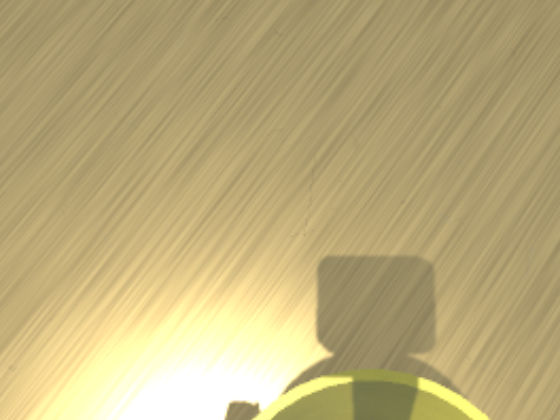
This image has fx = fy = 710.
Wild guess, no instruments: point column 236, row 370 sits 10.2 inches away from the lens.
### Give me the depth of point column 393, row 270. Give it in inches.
12.1 inches

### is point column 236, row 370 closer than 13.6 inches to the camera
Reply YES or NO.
YES

